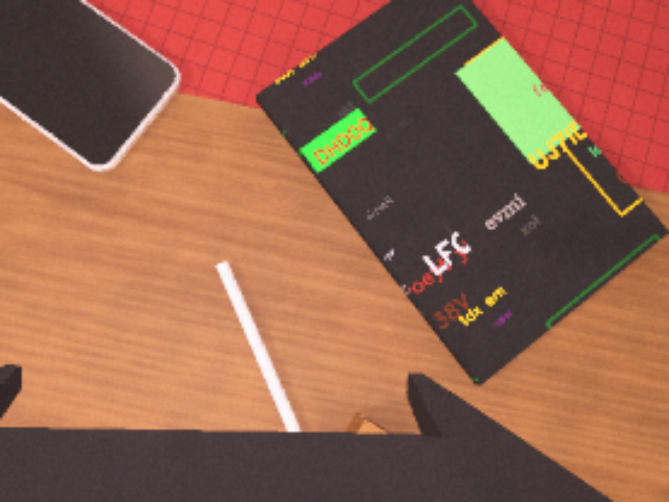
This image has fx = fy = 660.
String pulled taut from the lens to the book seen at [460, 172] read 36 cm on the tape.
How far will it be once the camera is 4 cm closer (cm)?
32 cm
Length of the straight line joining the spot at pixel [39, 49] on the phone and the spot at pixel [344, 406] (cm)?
25.6 cm
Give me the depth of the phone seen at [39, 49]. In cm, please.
35 cm
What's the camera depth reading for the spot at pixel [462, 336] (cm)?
34.9 cm
